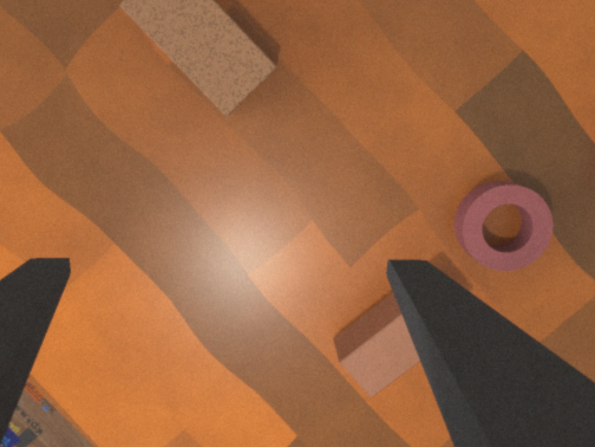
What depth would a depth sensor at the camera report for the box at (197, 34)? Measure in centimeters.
37.5
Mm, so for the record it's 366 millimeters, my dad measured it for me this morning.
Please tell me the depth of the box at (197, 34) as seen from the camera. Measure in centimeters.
36.6
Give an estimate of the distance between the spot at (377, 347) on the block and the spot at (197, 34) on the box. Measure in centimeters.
22
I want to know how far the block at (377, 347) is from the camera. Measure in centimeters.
39.8
